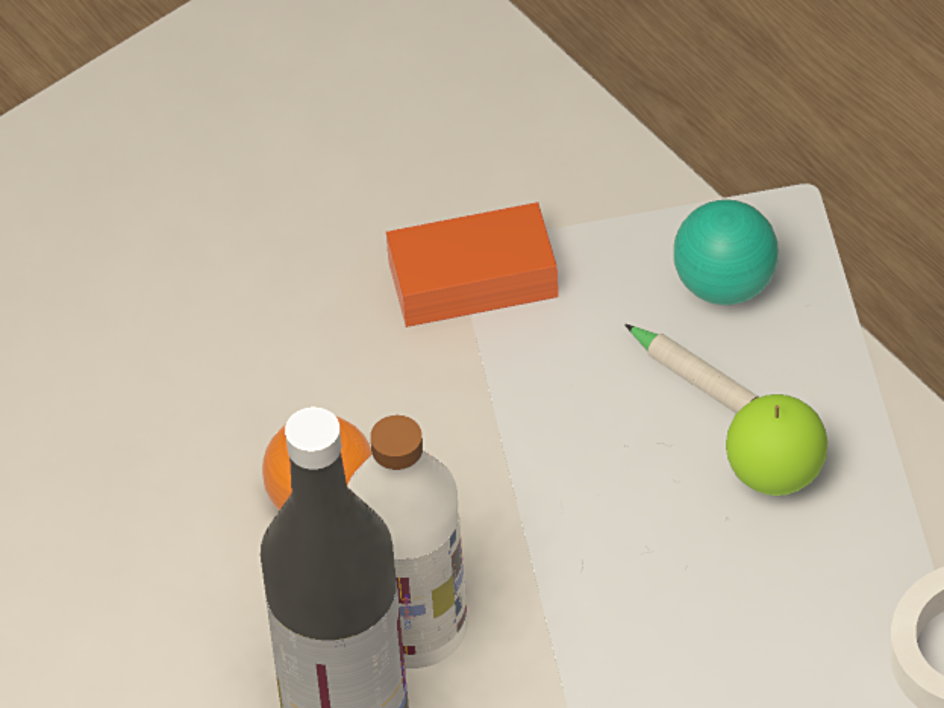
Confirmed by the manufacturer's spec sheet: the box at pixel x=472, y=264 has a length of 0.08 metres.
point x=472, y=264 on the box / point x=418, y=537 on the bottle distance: 0.24 metres
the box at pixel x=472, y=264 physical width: 0.05 metres
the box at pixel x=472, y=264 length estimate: 0.08 metres
